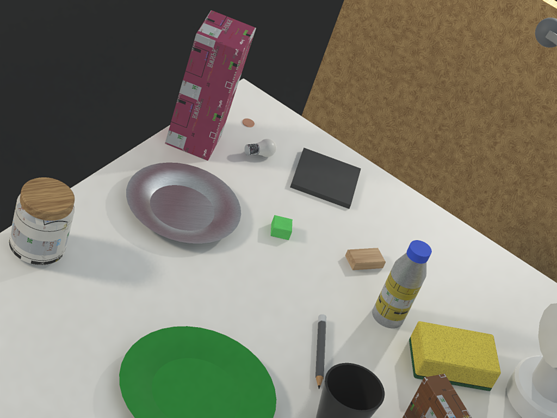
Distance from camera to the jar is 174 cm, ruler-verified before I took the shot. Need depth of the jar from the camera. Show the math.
Distance = 174.0 cm (as stated)
No estimate is needed, so the answer is 174.0 cm.
